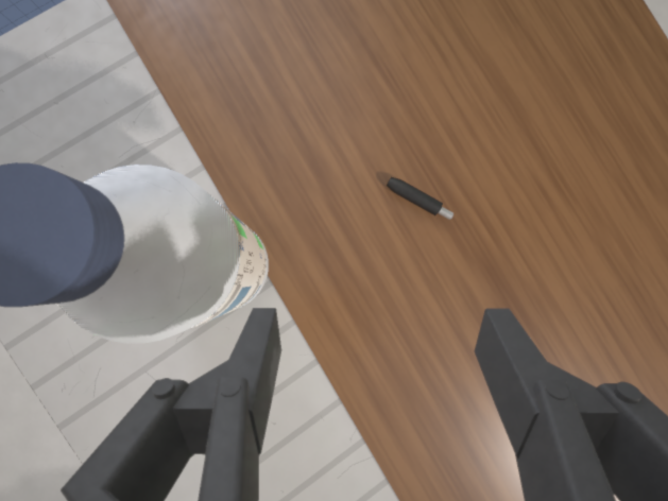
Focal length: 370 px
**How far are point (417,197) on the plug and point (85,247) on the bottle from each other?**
Around 8.4 in.

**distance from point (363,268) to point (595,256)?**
Around 6.8 in.

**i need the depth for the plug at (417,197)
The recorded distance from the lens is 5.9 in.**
5.9 in.

